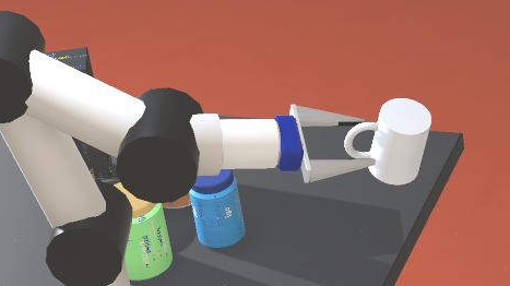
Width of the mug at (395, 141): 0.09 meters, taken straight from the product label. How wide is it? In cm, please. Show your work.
Actual size ~ 9.0 cm (your figure)
So the width is 9.0 cm.
